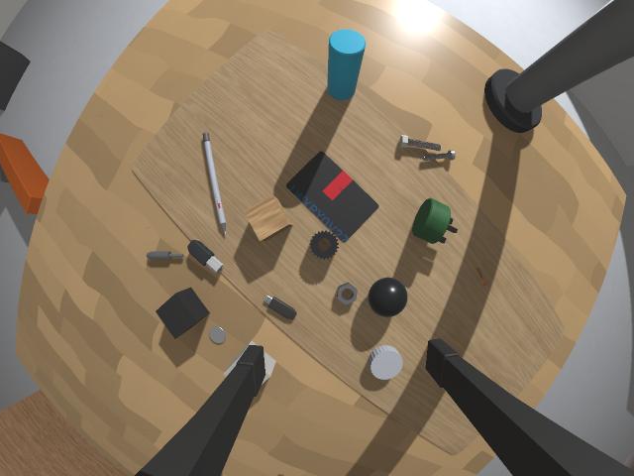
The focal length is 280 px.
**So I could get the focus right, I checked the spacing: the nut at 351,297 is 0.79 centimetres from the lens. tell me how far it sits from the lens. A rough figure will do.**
About 28 centimetres, going by the photo. Is 0.79 centimetres a typo?

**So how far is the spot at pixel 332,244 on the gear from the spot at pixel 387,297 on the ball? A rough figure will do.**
7 centimetres

